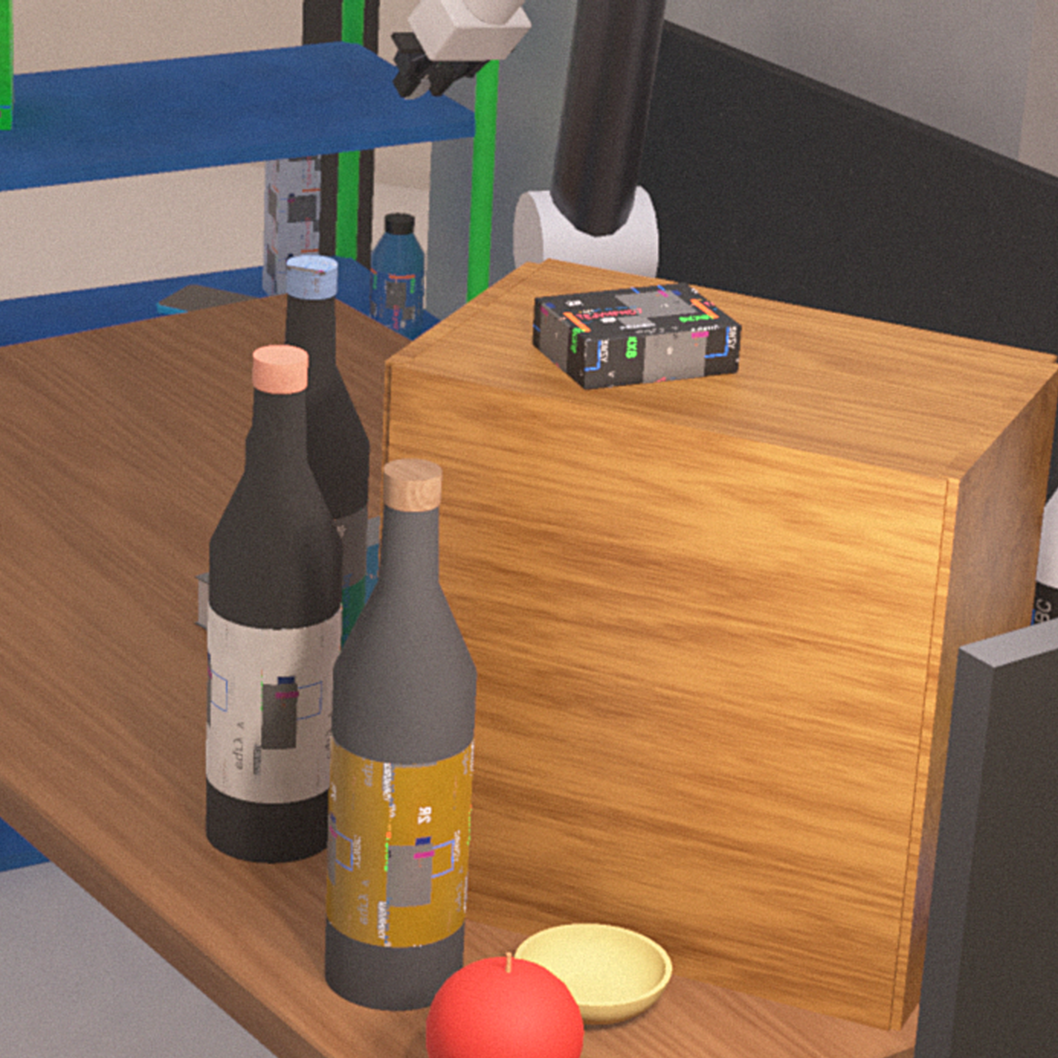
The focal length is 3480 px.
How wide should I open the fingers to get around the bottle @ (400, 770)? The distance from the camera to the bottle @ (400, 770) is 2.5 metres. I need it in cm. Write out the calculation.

Distance from the camera = 250.0 cm (your figure)
Opposite edges: (332, 731), (474, 737)
Size in the image = √((474 − 332)² + (737 − 731)²) = 142 px
Actual size = distance from the camera × size in the image / focal length = 250.0 × 142 / 3480 = 10.2 cm
